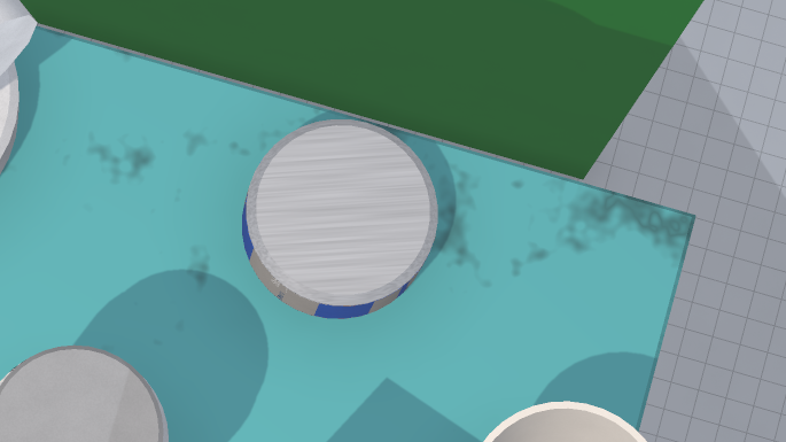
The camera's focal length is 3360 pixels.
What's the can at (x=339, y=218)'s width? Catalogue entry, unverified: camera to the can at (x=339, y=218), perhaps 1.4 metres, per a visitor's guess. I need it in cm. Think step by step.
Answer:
Distance: about 148.0 cm
Opposite edges: (250, 183), (428, 254)
Apparent size = sqrt((428 - 250)^2 + (254 - 183)^2) = 192 px
Physical size = distance * apparent size / focal length = 148.0 * 192 / 3360 = 8.5 cm
